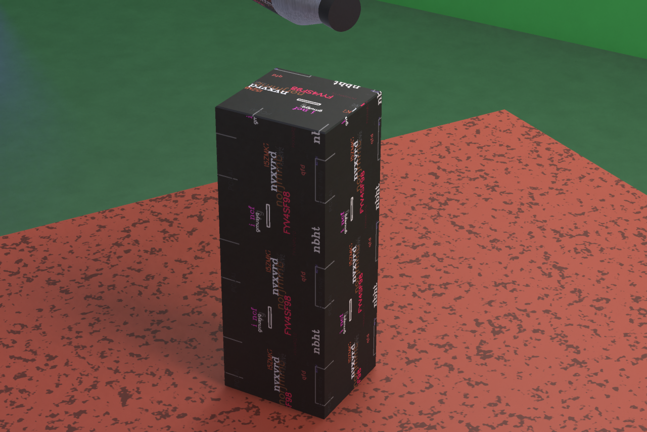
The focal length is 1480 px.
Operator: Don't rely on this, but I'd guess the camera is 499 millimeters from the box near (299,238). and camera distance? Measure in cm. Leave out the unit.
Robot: 87.1
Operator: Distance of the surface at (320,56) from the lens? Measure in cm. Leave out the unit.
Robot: 341.5
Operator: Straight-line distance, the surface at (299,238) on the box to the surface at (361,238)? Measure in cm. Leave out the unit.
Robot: 5.1
